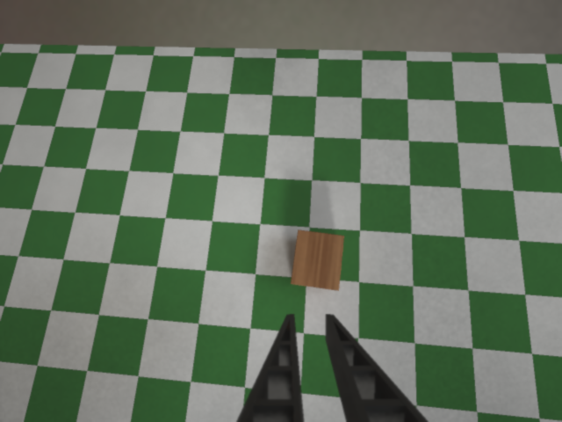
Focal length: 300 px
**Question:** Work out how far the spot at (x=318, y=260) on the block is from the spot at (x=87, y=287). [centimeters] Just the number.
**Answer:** 19

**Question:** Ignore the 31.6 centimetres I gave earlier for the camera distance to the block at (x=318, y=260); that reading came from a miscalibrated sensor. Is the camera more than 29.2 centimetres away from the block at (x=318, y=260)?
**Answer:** nope

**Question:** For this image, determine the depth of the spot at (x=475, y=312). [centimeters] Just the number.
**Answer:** 22.1

